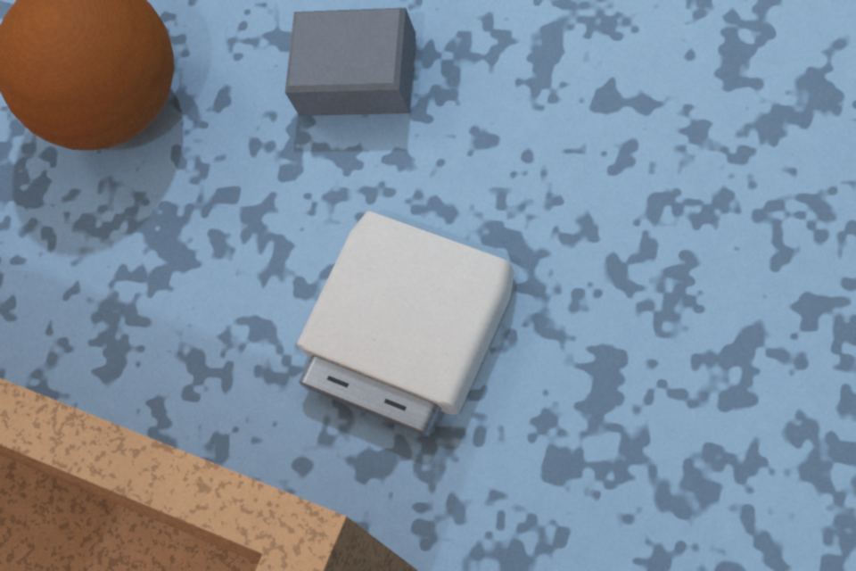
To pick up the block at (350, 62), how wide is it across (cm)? 3 cm
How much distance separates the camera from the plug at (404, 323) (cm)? 31.8 cm
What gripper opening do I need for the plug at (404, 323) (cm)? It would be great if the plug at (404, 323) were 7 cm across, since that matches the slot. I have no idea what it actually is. 4.1 cm
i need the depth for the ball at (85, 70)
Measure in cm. 32.4 cm
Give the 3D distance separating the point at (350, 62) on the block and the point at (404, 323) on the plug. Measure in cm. 6.6 cm
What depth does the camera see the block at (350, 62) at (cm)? 33.8 cm
